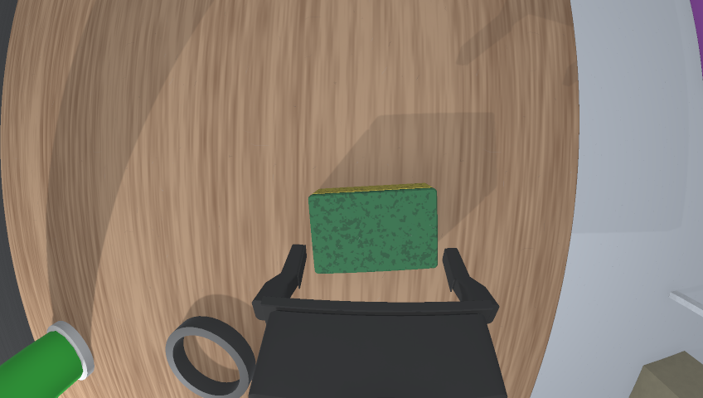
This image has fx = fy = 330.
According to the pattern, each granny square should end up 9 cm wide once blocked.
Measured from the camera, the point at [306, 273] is 28 cm away.
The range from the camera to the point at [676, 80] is 103 cm.
